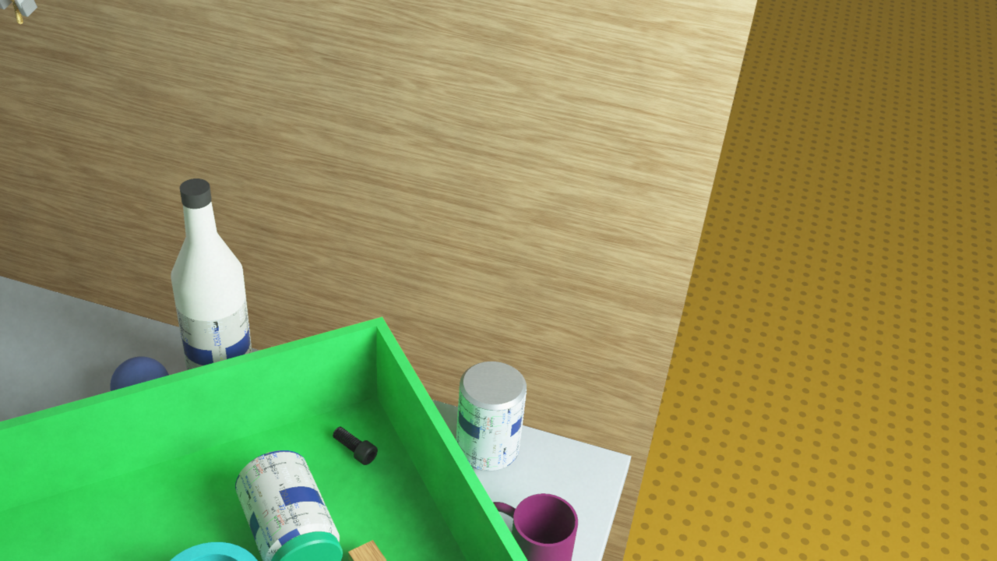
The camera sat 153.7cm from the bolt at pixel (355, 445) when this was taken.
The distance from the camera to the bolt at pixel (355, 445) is 153.7cm.
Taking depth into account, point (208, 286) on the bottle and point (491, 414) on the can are 41.6cm apart.
